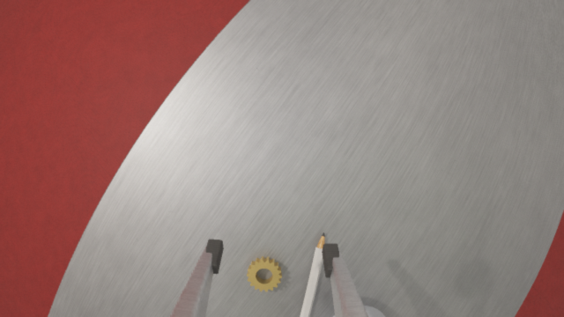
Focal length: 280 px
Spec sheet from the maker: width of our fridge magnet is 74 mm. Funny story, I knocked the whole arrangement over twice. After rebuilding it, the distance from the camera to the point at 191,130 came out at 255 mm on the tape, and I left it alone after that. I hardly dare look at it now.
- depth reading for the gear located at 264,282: 235 mm
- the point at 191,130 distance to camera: 255 mm
